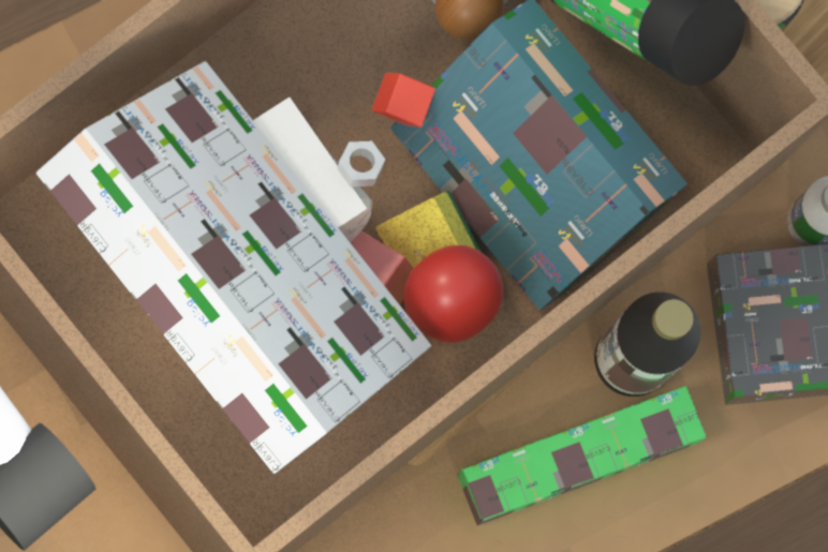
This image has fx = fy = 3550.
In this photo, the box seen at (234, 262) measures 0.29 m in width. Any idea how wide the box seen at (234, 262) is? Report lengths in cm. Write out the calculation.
Physical span ≈ 29.0 cm, as given
So the width is 29.0 cm.
